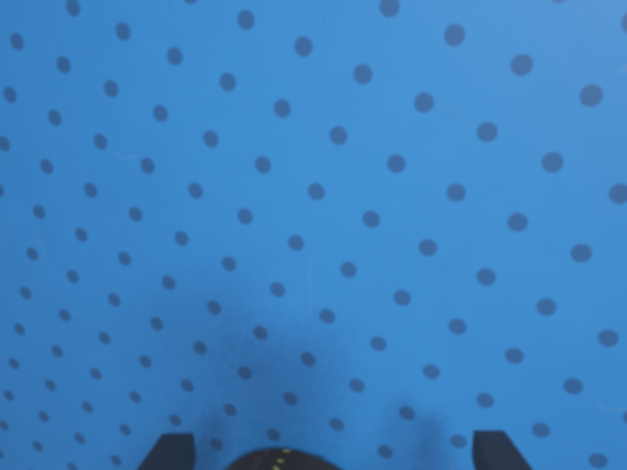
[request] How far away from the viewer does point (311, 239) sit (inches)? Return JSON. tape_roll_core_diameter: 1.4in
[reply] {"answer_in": 8.6}
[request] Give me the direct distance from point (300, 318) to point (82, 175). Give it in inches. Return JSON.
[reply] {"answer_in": 4.2}
